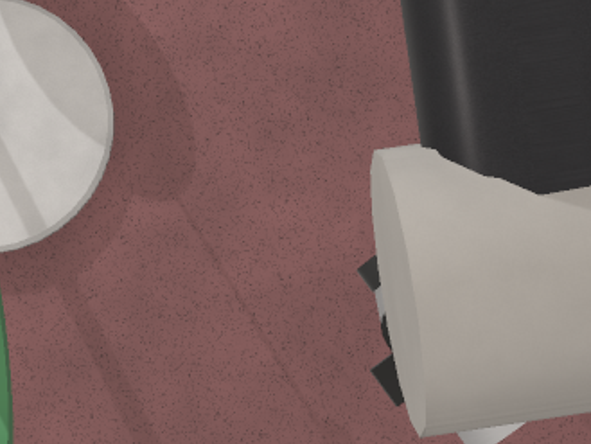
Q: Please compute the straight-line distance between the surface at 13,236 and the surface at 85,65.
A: 10.4cm
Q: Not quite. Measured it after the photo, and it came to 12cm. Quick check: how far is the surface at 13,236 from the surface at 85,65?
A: 12cm
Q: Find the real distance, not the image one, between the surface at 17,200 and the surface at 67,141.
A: 5cm
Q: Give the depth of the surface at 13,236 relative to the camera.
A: 114.8cm
